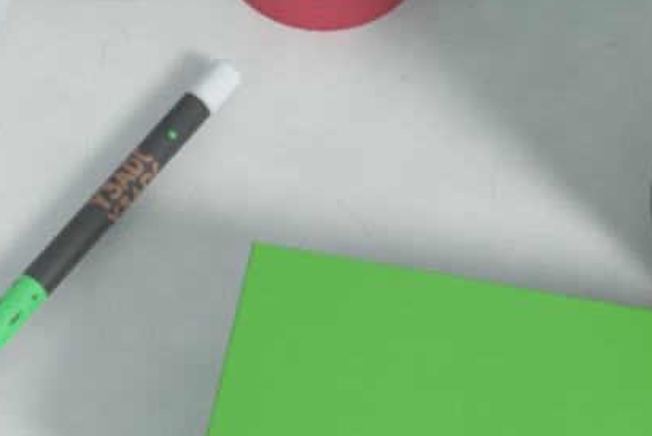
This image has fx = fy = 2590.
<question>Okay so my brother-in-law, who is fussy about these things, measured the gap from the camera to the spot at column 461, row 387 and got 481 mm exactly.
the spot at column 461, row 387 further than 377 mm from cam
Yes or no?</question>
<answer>Yes</answer>
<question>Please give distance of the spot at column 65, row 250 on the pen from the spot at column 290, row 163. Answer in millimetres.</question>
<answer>About 52 mm</answer>
